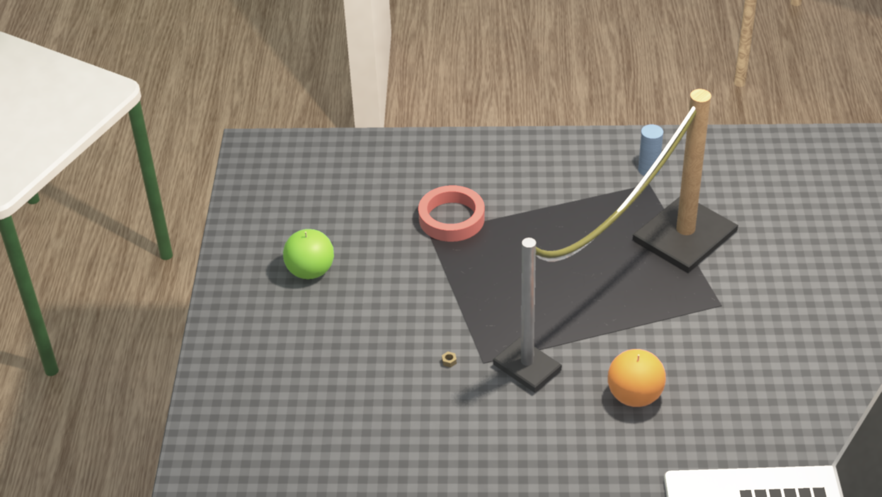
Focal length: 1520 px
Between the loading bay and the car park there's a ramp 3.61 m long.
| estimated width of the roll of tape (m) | 0.1 |
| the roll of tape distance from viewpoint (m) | 2.33 |
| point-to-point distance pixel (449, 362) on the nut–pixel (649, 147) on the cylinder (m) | 0.51 |
